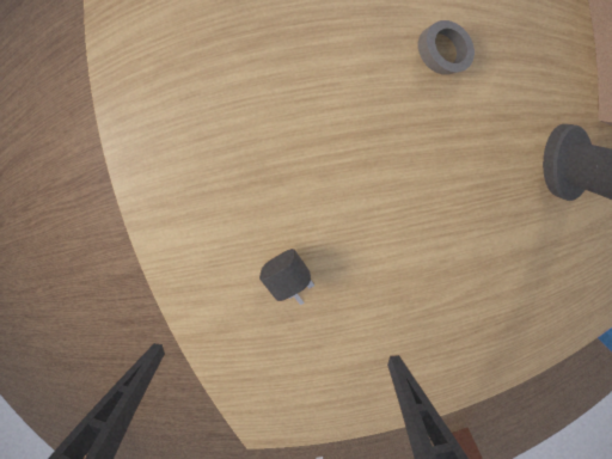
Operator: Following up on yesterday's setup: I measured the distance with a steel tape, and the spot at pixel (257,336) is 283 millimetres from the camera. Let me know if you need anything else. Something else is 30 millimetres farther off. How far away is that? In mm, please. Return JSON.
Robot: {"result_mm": 313}
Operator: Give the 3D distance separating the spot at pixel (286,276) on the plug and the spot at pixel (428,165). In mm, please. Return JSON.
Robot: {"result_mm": 151}
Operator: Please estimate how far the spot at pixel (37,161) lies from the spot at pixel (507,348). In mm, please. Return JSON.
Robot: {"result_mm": 1688}
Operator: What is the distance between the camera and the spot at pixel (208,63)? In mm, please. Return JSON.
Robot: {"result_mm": 193}
